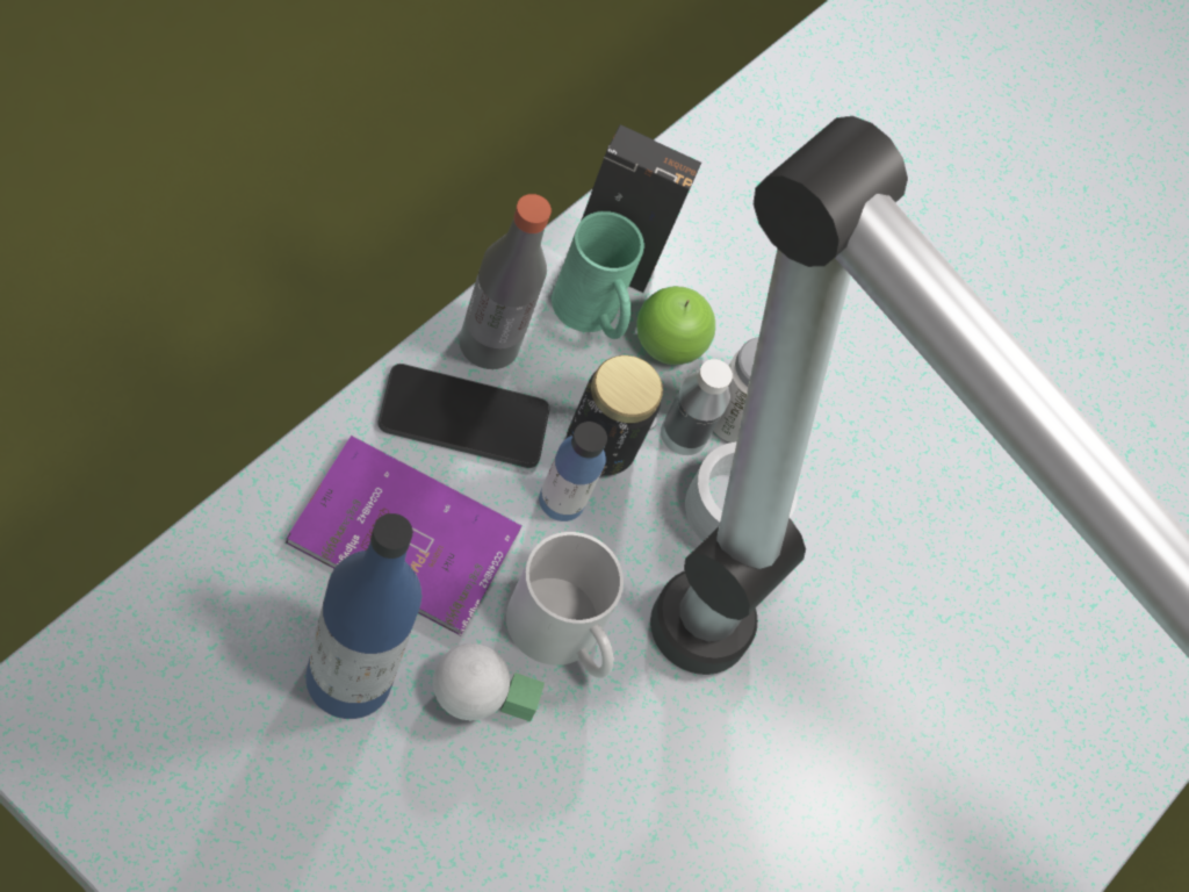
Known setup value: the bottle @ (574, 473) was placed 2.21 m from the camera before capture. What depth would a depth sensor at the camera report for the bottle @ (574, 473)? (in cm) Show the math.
Depth ≈ 221.0 cm (from the question)
There's nothing to calculate: the depth is 221.0 cm.
